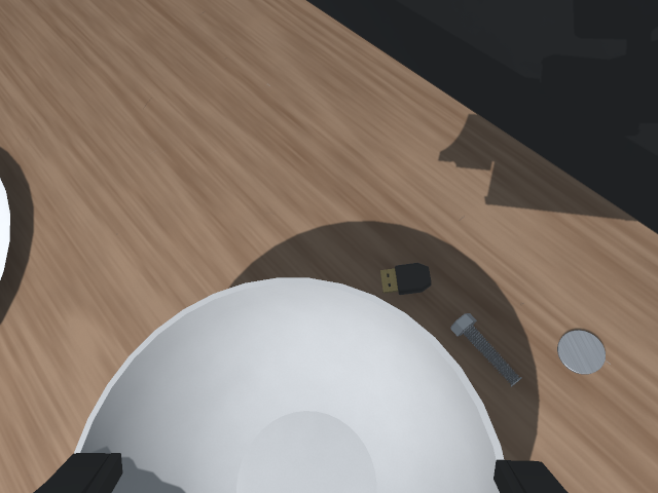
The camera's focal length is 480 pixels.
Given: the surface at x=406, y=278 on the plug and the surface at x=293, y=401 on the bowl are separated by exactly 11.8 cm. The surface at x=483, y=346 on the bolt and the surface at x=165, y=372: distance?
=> 20.9 cm
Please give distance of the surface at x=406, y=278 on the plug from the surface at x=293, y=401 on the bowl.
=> 11.8 cm
